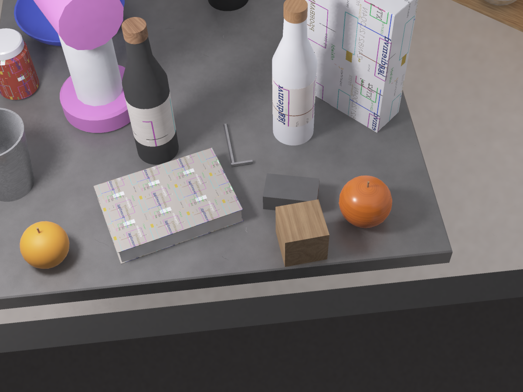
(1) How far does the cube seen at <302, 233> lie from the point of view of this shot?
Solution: 952 millimetres, roughly.
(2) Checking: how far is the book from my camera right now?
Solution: That's 1019 millimetres.
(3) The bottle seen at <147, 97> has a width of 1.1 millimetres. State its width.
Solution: It looks closer to 58 millimetres, so I'd double-check that 1.1 millimetres.
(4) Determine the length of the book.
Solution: 172 millimetres or so.
